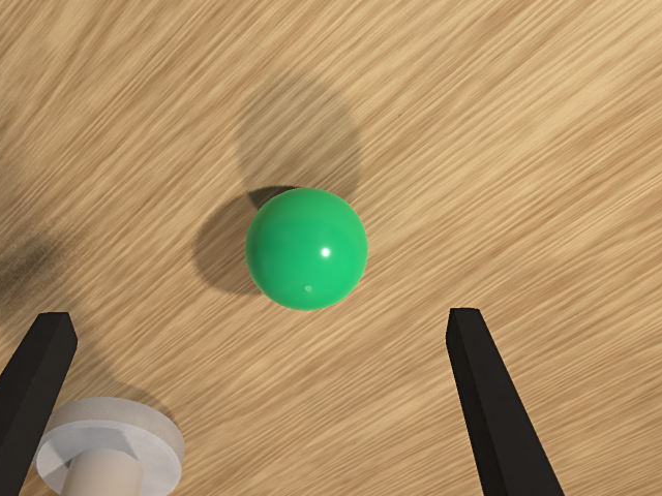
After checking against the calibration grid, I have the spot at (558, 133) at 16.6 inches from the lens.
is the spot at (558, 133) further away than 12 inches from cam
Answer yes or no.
yes
